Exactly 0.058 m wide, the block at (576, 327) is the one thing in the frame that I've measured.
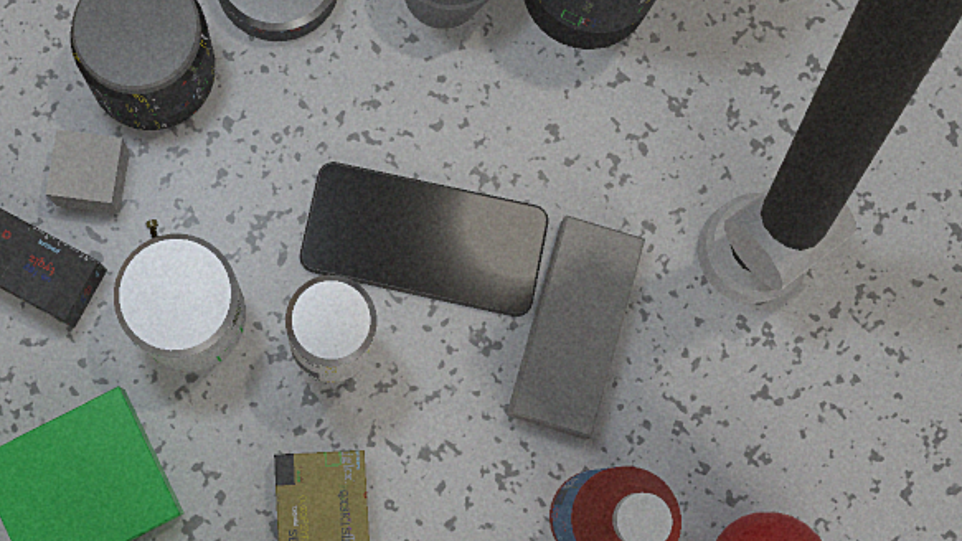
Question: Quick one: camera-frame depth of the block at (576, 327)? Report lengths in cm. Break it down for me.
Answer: Real size = 5.8 cm (your figure)
Edge pixels: (535, 316), (618, 339)
Size in the image = √((618 − 535)² + (339 − 316)²) = 86 px
Focal length ≈ 1670 px
Depth = focal length × real size / size in the image = 1670 × 5.8 / 86 = 112.6 cm
